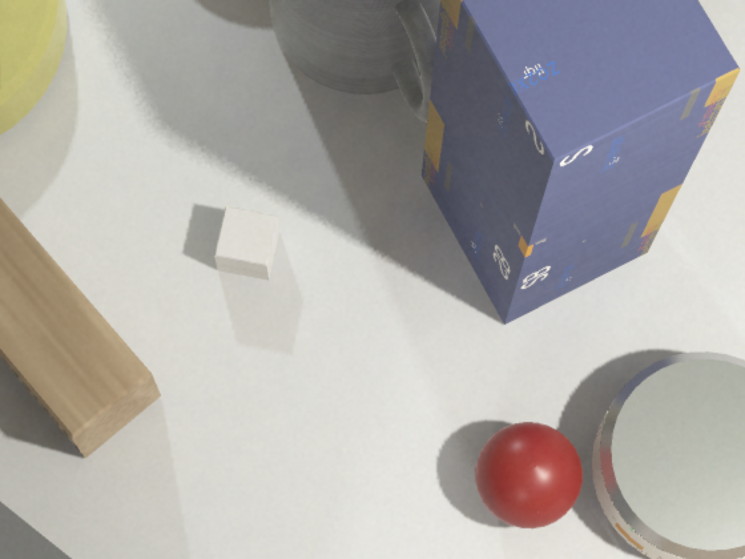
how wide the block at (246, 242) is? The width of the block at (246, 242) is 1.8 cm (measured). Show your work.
Physical size ~ 1.8 cm (your figure)
There's nothing to calculate: the width is 1.8 cm.
